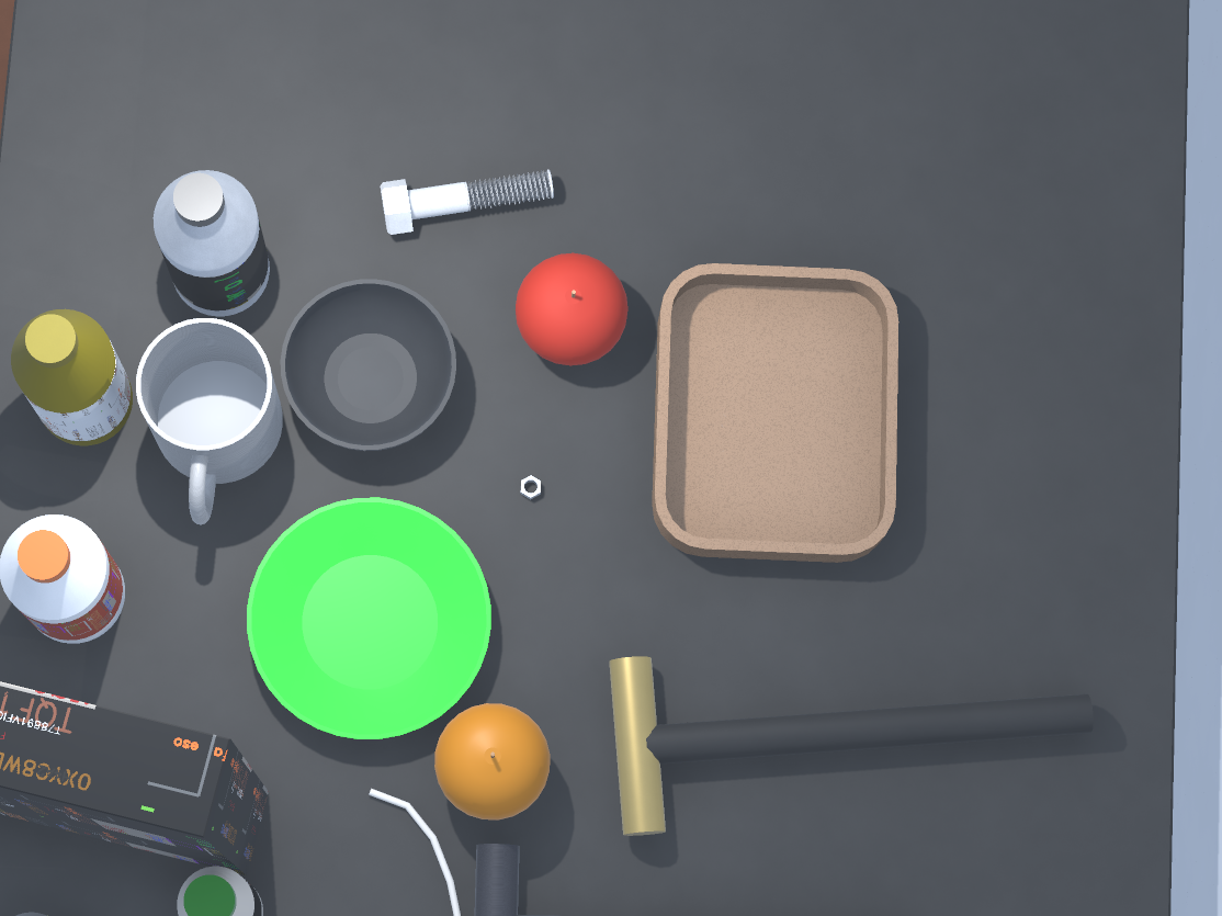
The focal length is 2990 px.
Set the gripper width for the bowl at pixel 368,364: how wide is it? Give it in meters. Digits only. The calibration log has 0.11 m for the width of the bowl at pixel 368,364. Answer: 0.11
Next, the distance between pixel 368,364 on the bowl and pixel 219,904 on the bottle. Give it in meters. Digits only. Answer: 0.38
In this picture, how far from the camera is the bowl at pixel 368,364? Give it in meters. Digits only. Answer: 1.91
